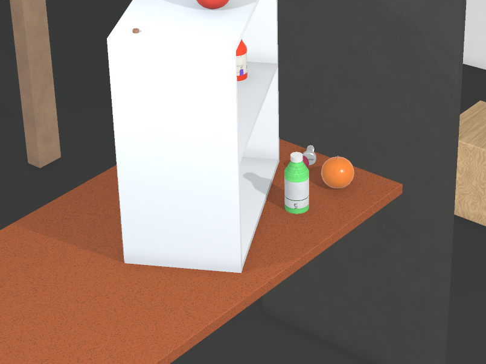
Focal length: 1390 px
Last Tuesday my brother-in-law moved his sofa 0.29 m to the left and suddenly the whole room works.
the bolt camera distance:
3.61 m.
